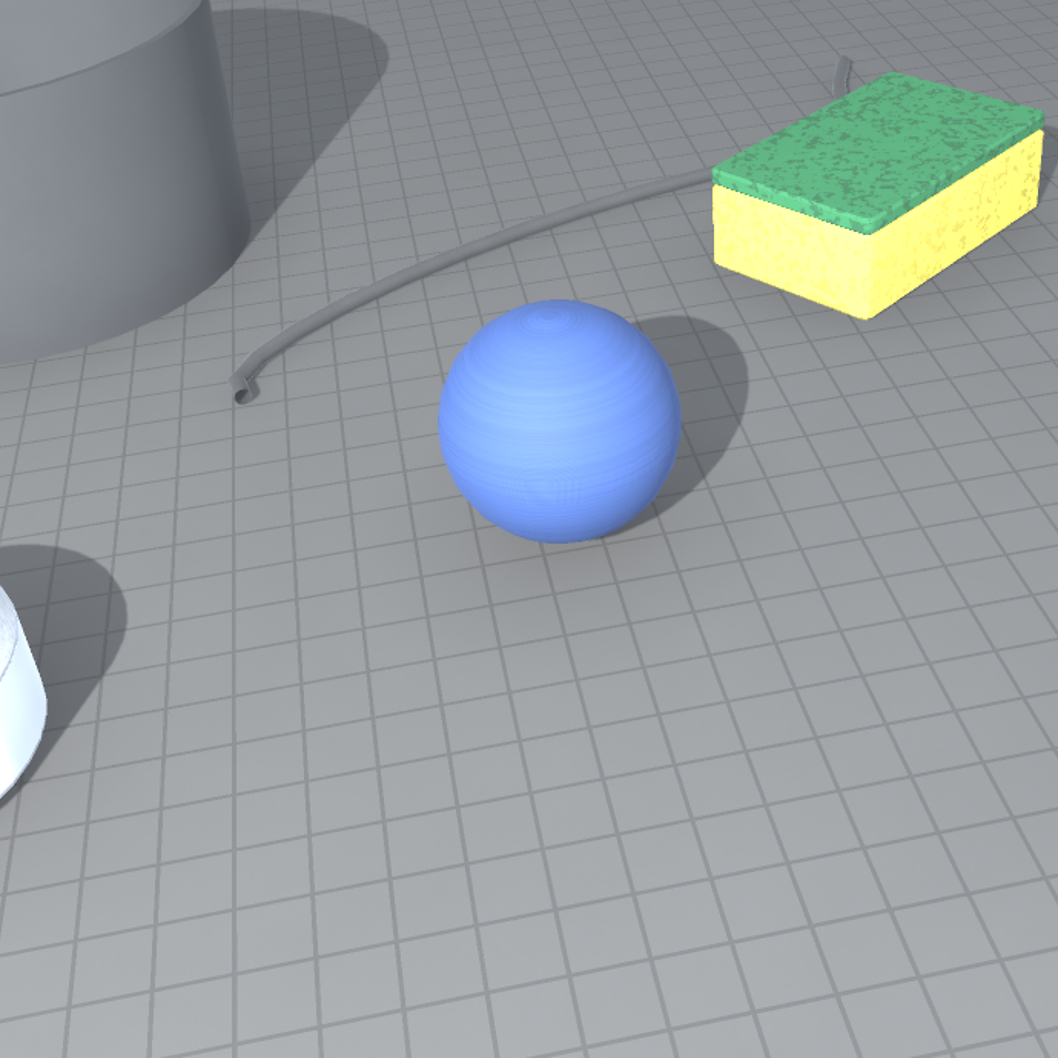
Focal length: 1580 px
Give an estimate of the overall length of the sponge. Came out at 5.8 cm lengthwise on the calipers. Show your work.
Real size = 5.8 cm (given)
Answer: 5.8 cm
